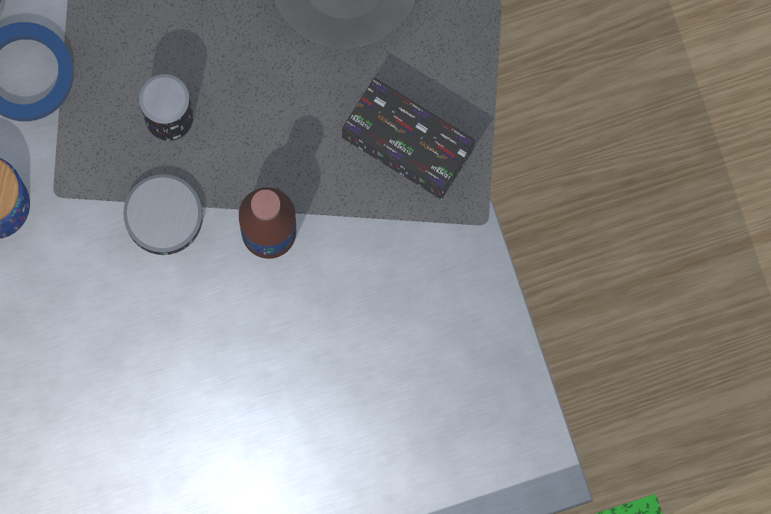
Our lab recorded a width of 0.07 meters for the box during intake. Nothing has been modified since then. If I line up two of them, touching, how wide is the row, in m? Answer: 0.14 meters
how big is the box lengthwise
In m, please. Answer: about 0.13 meters
